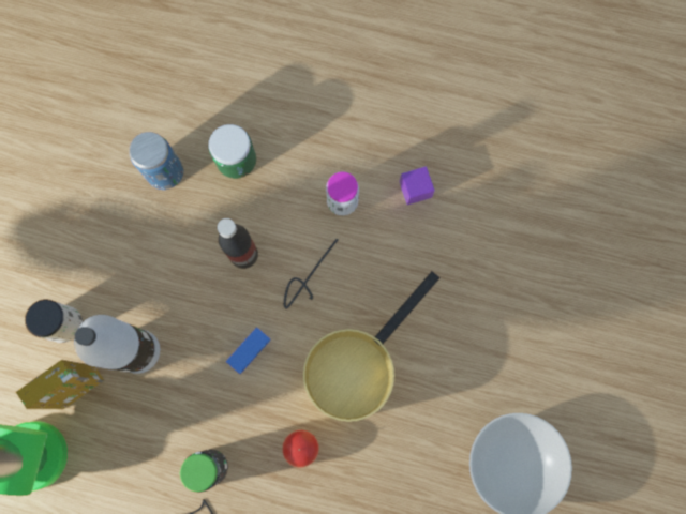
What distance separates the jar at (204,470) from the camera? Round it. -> The camera is 1.3 metres from the jar at (204,470).
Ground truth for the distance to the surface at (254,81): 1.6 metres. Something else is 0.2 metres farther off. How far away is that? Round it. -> It works out to 1.8 metres.
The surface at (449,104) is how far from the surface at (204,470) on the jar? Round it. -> I get 0.9 metres.
